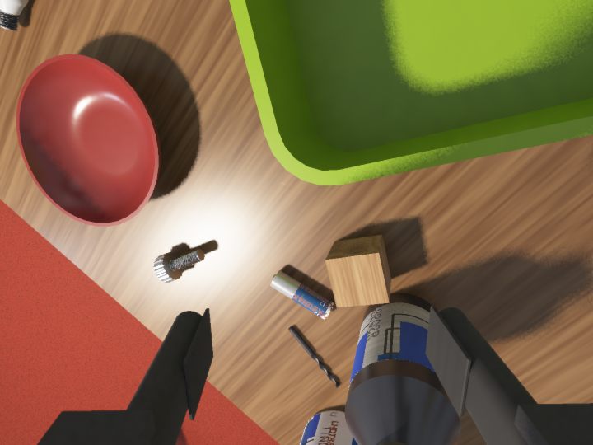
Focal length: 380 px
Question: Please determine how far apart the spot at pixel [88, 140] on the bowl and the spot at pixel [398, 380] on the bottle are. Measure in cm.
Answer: Roughly 29 cm

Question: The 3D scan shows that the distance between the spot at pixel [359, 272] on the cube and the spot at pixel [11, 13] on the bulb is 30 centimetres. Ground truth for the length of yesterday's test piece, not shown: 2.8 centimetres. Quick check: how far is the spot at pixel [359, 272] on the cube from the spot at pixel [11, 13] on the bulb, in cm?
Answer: 30 cm

